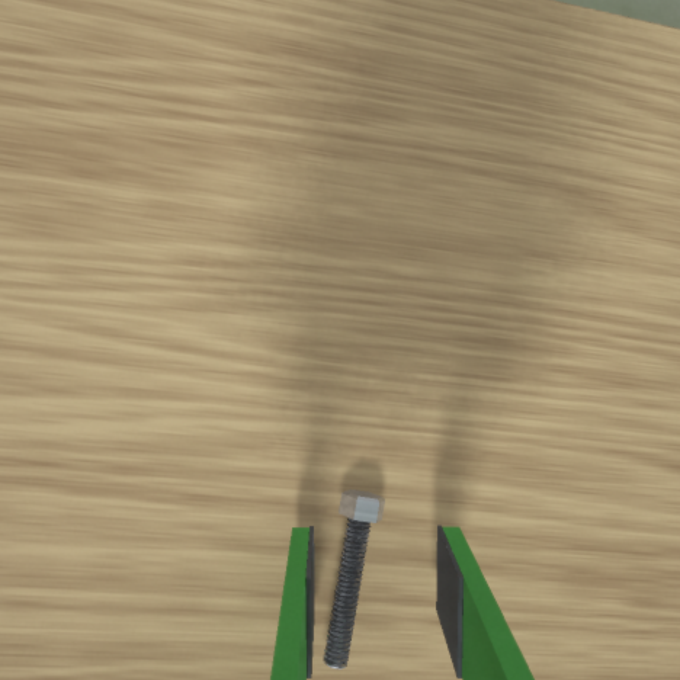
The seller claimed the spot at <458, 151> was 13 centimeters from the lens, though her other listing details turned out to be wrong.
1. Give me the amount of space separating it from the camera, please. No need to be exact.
15 centimeters
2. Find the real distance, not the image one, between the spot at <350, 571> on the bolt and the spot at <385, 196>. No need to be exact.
9 centimeters
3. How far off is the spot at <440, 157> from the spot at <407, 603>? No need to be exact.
11 centimeters
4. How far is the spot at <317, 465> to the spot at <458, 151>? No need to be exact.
9 centimeters
